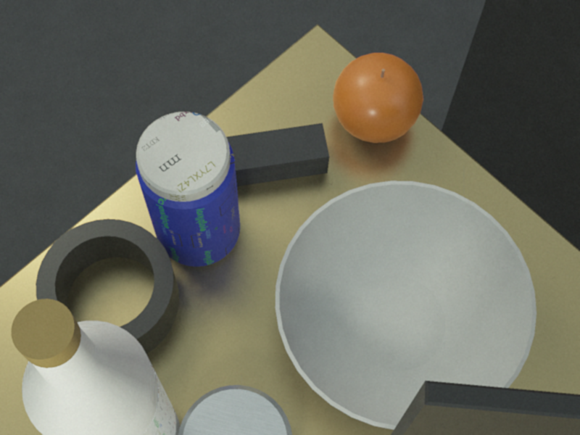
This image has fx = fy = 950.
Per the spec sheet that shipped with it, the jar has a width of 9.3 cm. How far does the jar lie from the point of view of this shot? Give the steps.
True size = 9.3 cm (as stated)
Opposite edges: (143, 193), (235, 184)
Size in the image = sqrt((235 - 143)**2 + (193 - 184)**2) = 92 px
Depth = focal length * true size / size in the image = 950 * 9.3 / 92 = 96.0 cm
